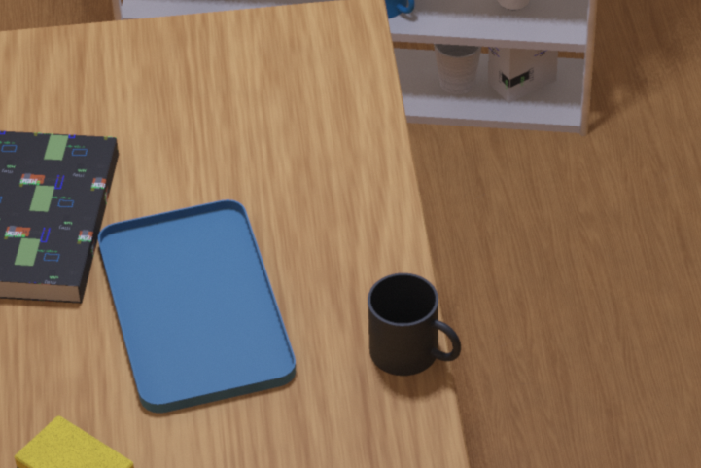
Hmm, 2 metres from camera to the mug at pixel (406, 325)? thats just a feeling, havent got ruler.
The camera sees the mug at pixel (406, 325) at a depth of 2.5 metres.
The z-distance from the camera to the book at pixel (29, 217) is 2.7 metres.
